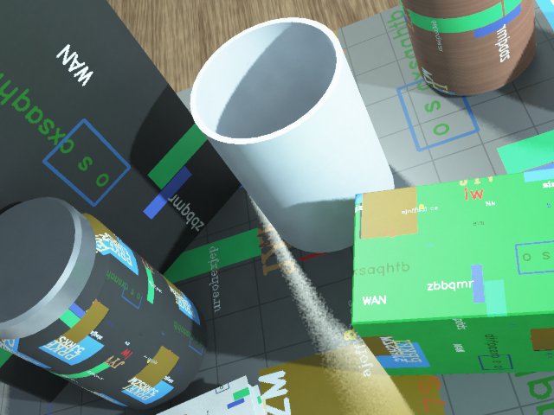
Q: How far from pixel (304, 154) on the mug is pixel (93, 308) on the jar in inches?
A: Around 4.7 in
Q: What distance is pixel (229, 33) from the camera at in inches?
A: Around 71.7 in
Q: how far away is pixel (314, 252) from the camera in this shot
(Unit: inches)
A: Around 15.1 in
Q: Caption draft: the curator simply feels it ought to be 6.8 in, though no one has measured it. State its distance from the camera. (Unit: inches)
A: Around 15.1 in
